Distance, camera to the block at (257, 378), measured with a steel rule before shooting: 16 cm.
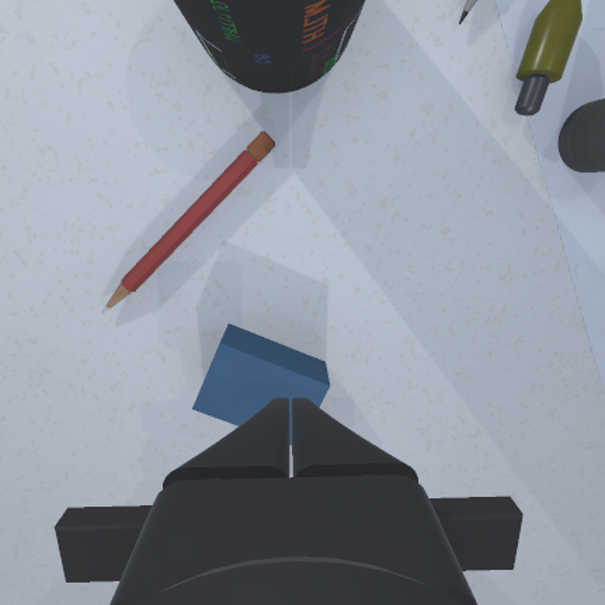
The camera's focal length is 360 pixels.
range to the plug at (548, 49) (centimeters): 13
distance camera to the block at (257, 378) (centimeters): 16
